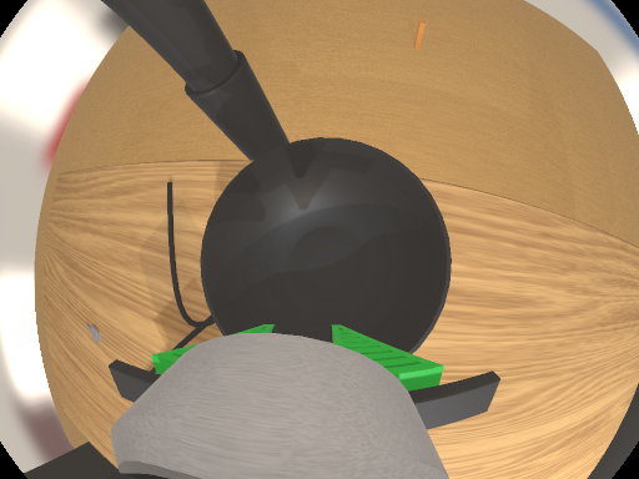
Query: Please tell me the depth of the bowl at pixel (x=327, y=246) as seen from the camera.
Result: around 197 mm
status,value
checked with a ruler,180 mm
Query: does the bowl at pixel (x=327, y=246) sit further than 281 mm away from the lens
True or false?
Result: false
